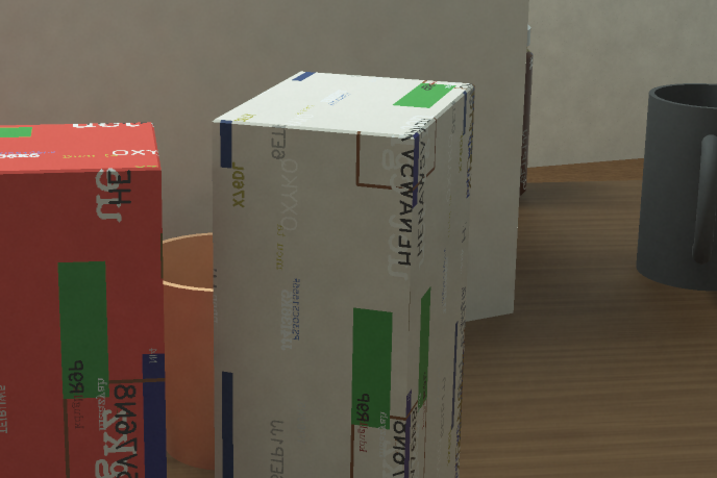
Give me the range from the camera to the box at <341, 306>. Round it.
47 cm
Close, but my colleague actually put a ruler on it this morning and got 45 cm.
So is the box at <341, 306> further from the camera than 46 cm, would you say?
nope
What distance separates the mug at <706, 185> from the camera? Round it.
75 cm
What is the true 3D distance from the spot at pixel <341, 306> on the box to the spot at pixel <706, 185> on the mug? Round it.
36 cm
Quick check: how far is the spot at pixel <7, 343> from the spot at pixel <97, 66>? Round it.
21 cm
